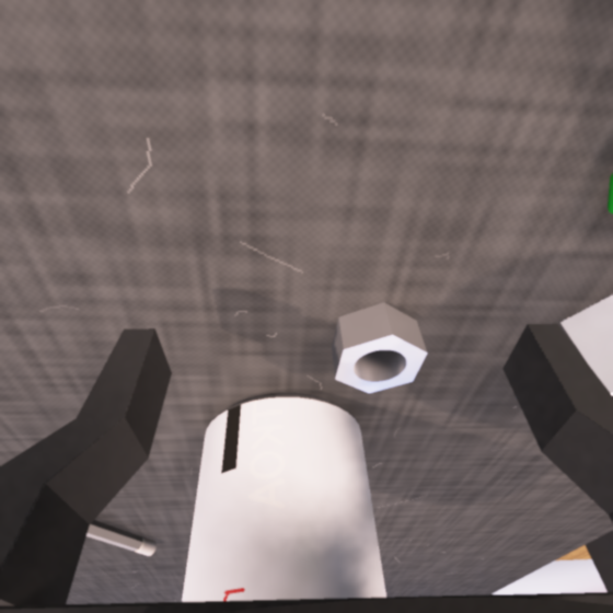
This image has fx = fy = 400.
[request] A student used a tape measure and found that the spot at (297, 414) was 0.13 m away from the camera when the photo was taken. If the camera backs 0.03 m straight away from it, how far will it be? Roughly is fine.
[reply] 0.16 m
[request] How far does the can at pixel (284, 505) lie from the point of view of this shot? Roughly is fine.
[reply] approximately 0.11 m
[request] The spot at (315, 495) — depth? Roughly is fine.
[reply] approximately 0.11 m
